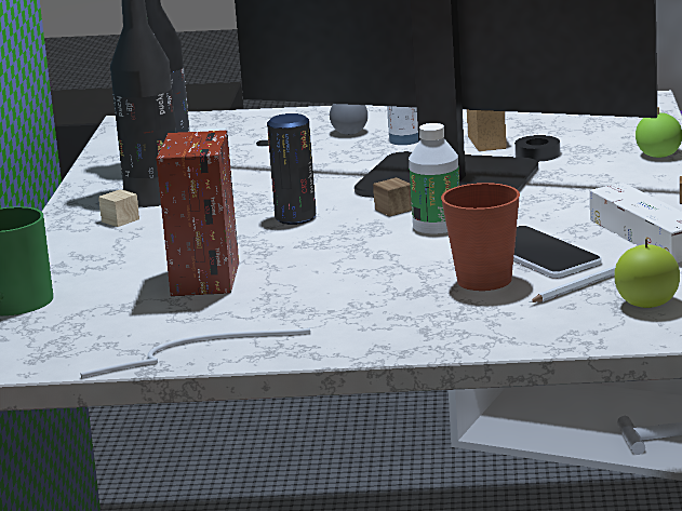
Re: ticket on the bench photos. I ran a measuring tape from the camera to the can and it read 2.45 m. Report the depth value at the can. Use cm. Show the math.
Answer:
Distance from the camera ≈ 245.0 cm (from the question)
So the depth is 245.0 cm.
